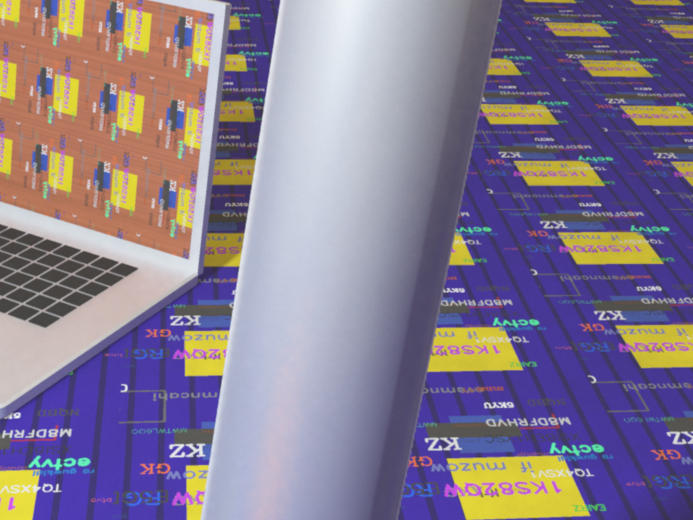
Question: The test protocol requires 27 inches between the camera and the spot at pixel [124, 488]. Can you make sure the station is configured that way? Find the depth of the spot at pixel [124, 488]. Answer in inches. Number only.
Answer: 30

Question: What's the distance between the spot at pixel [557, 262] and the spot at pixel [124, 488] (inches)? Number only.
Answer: 18.2

